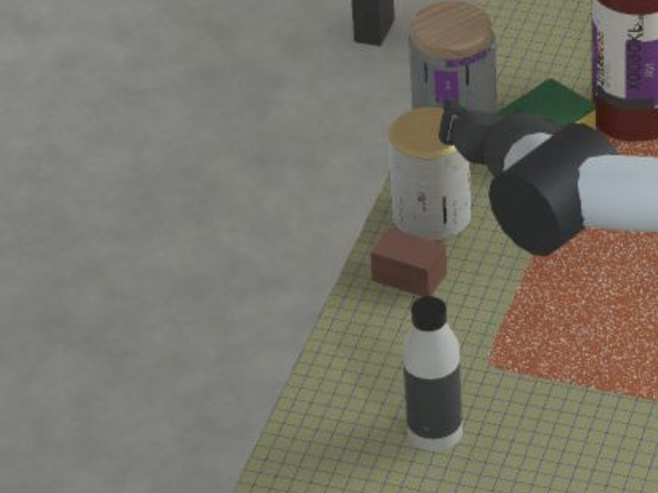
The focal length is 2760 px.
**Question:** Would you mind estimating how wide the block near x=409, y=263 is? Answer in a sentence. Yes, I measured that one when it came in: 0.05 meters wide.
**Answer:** In reality, the block near x=409, y=263 is 0.05 meters wide.

